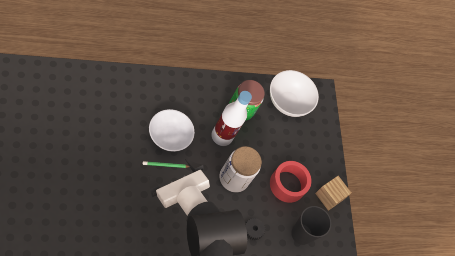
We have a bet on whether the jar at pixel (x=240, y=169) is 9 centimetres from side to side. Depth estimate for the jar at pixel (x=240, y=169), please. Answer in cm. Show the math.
True size ≈ 8.0 cm
Edges: (227, 159), (253, 178)
Size in pixels = √((253 - 227)² + (178 - 159)²) = 32 px
Focal length ≈ 760 px
Distance = focal length × true size / size in pixels = 760 × 8.0 / 32 = 190.0 cm
